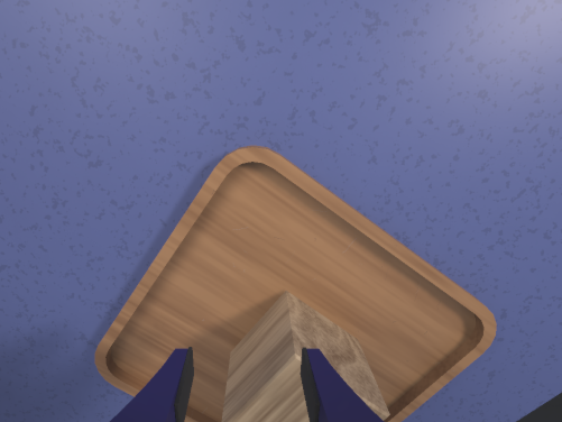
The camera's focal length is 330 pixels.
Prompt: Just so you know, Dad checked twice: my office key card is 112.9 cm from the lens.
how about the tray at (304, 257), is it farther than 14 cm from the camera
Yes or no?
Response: Yes

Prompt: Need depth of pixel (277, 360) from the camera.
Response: ~13.6 cm

